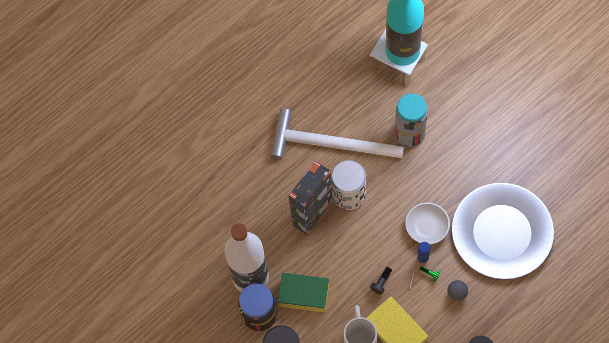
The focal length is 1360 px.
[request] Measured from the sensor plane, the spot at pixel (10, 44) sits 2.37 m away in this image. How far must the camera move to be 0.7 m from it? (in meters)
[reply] 1.67
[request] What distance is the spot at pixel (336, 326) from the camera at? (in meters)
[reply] 2.16
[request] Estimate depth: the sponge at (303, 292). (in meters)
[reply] 2.16
